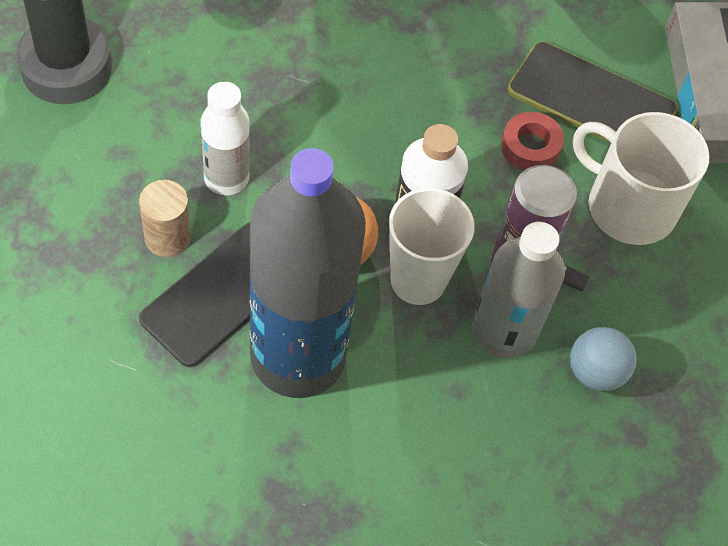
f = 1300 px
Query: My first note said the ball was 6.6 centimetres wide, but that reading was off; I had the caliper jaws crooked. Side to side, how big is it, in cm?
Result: Width-wise, the ball comes in at 5.5 centimeters.
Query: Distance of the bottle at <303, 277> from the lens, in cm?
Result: The camera sees the bottle at <303, 277> at a depth of 97.5 centimeters.
